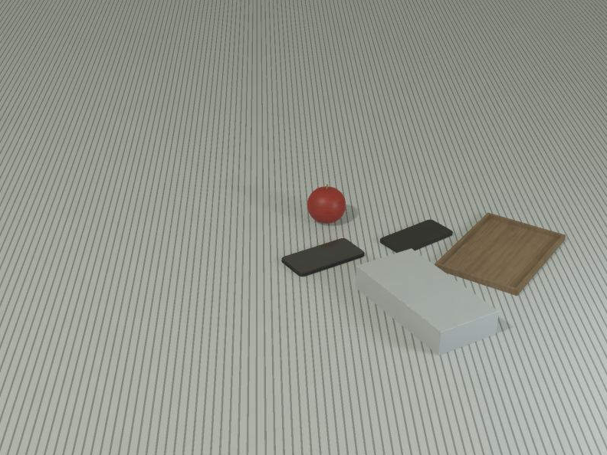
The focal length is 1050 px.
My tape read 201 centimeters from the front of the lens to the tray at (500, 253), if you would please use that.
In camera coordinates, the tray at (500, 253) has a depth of 201 centimeters.
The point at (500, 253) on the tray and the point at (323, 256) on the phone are 34 centimeters apart.
